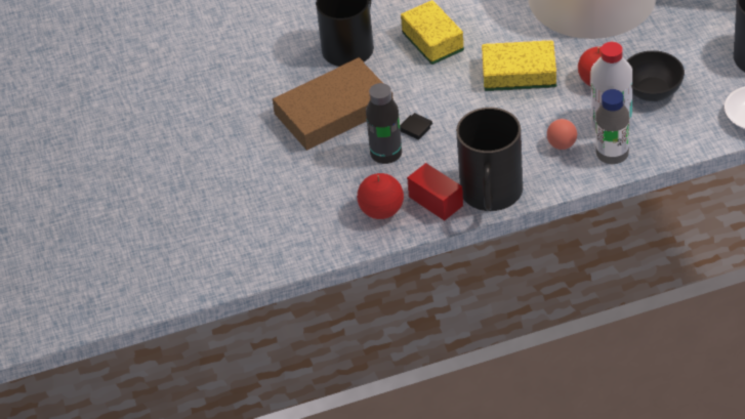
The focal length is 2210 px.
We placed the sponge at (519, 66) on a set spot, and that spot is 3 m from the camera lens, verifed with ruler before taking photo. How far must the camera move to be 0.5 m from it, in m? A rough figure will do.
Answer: 2.5 m
